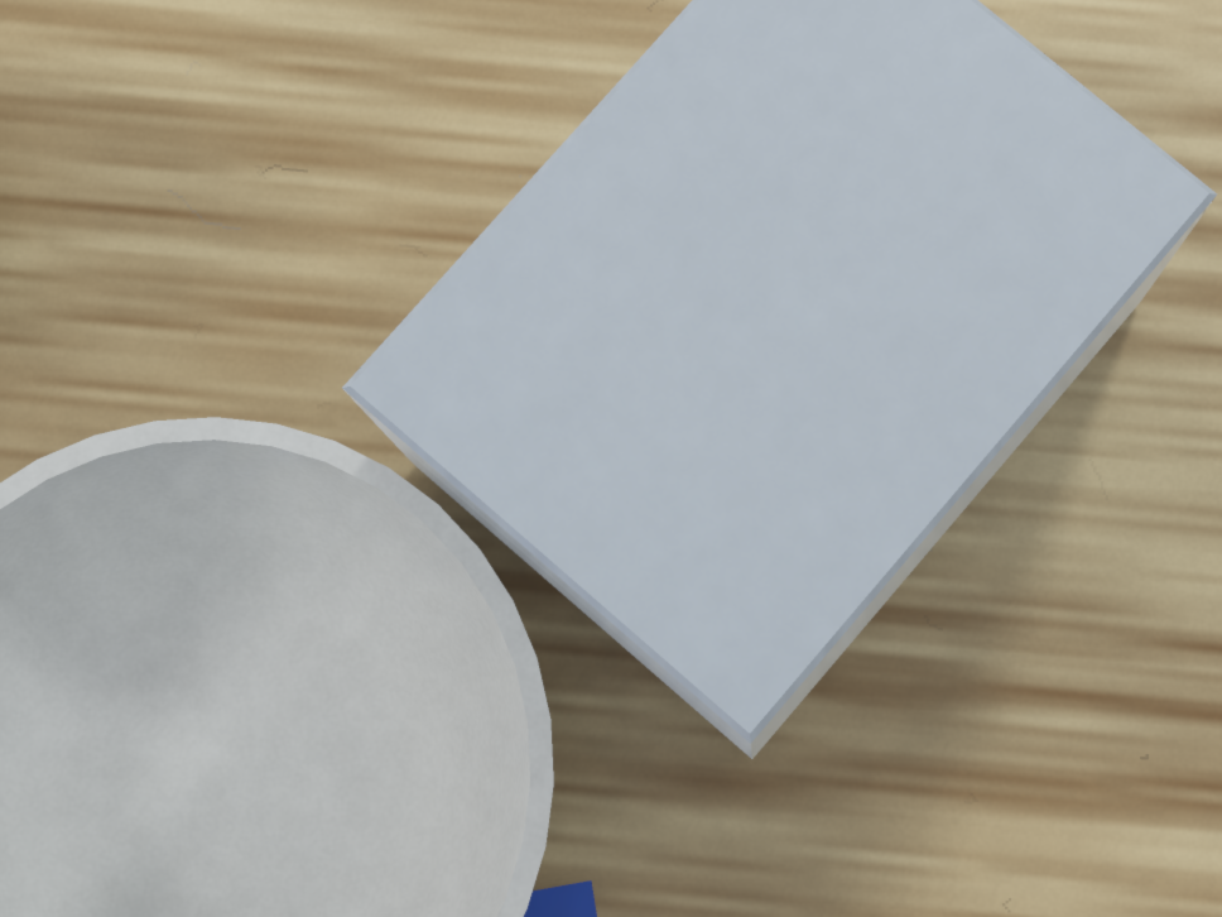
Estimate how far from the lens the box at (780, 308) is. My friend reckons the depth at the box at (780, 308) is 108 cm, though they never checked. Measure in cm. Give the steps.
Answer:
Physical span ≈ 8.7 cm
Edge pixels: (544, 576), (1013, 29)
Span in the image = √((1013 - 544)² + (576 - 29)²) = 721 px
Focal length ≈ 2510 px
Depth = focal length × physical span / span in the image = 2510 × 8.7 / 721 = 30.3 cm
